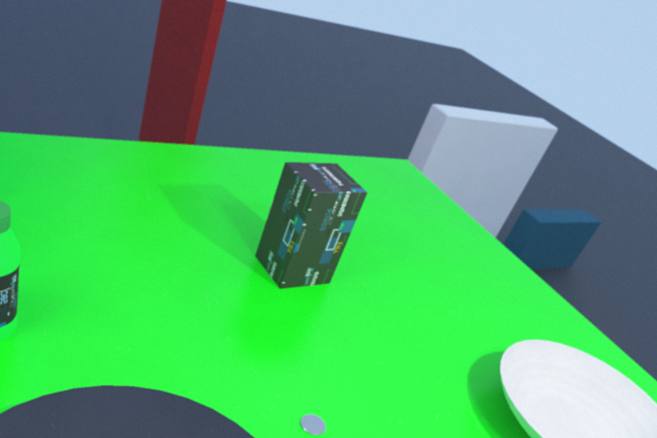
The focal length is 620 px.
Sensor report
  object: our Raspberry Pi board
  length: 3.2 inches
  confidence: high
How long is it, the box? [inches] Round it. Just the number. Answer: 6
